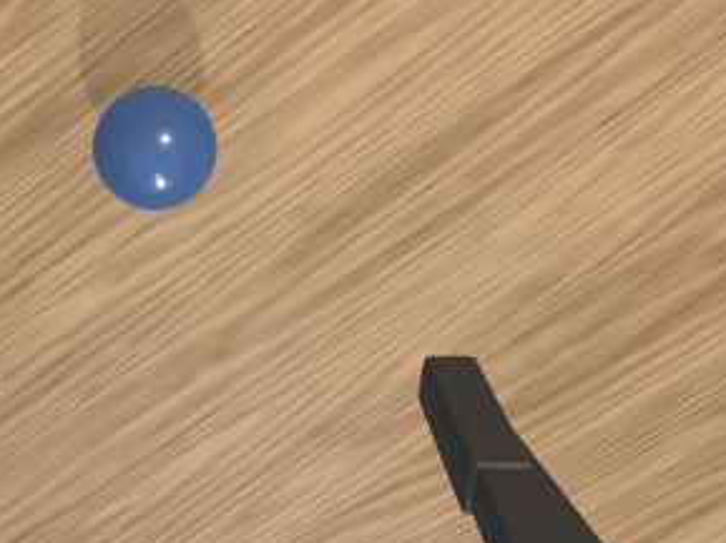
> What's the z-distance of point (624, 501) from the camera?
Point (624, 501) sits about 36.6 cm away.
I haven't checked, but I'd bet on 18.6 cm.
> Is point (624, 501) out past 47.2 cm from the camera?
no
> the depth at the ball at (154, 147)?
The camera is 19 cm from the ball at (154, 147).
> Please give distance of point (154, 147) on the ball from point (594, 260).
Around 18.4 cm.
